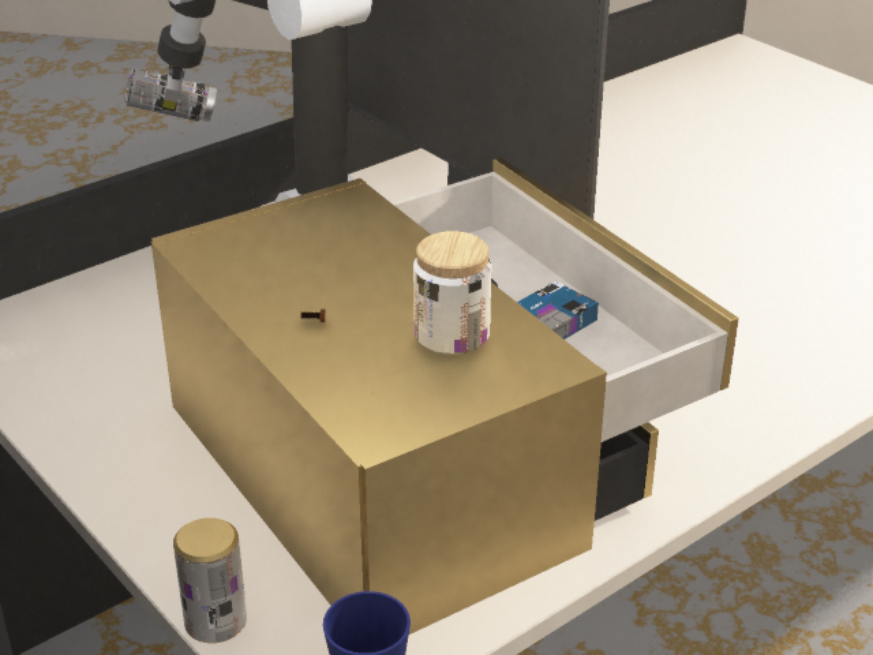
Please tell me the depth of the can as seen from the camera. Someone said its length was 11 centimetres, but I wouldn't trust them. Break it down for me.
Real size ~ 13.1 cm
Opposite edges: (203, 519), (216, 641)
Size in the image = sqrt((216 - 203)**2 + (641 - 519)**2) = 123 px
Focal length ~ 1390 px
Distance from the camera = focal length * real size / size in the image = 1390 * 13.1 / 123 = 148.0 cm
